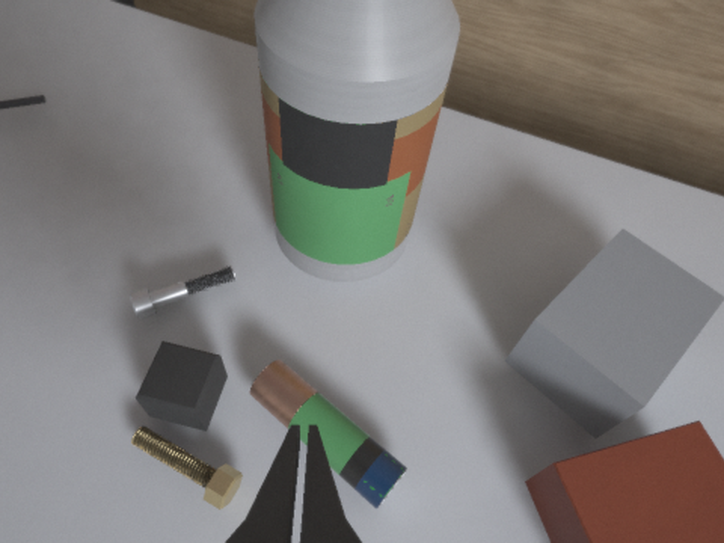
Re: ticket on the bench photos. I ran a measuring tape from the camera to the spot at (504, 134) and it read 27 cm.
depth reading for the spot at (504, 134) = 27 cm.
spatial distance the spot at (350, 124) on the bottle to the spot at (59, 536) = 14.9 cm.
